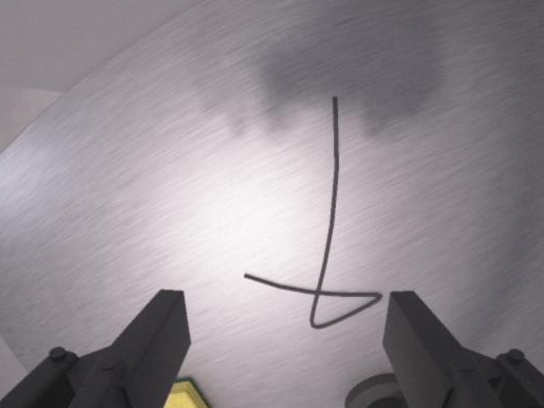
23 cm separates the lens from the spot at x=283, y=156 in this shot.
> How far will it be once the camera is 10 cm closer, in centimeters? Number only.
13
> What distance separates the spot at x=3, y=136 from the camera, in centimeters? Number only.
91
